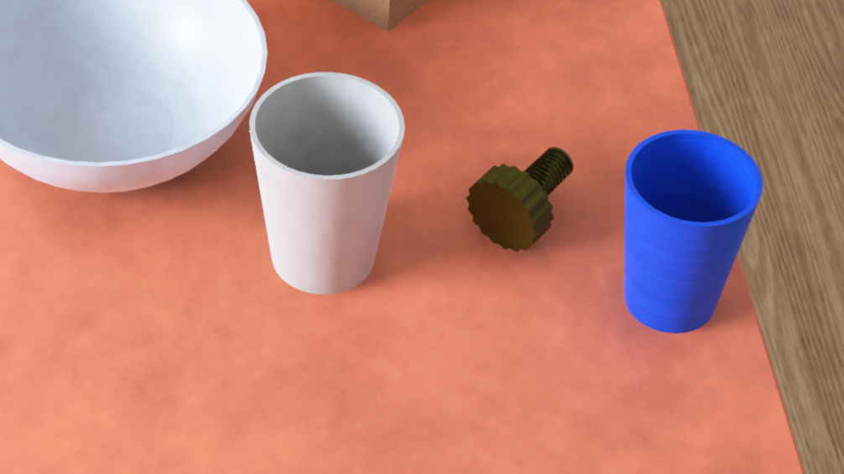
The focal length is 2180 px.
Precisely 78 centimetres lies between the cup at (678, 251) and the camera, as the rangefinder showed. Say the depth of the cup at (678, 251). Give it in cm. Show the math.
Distance ≈ 78.0 cm, as given
No estimate is needed, so the answer is 78.0 cm.
